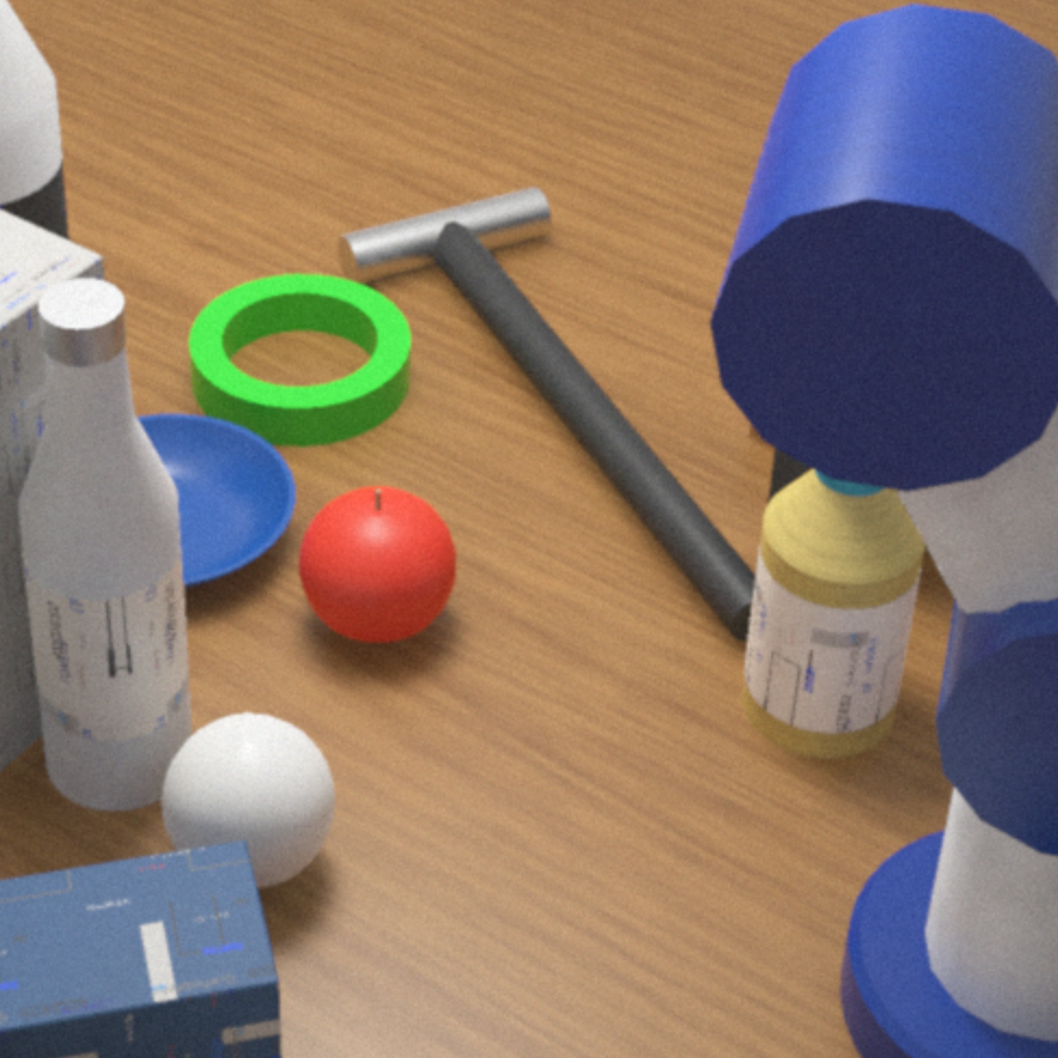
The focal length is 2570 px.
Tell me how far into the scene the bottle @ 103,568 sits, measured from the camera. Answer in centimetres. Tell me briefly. Around 95.4 cm.
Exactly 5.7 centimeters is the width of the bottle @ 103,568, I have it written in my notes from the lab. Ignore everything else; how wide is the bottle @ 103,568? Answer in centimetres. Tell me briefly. 5.7 cm
